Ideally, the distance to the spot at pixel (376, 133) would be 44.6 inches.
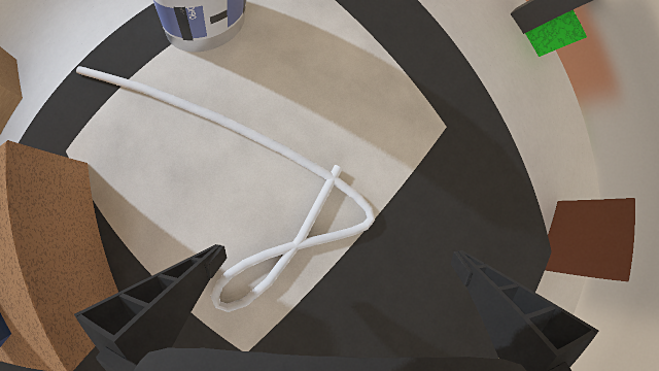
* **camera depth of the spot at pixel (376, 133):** 7.1 inches.
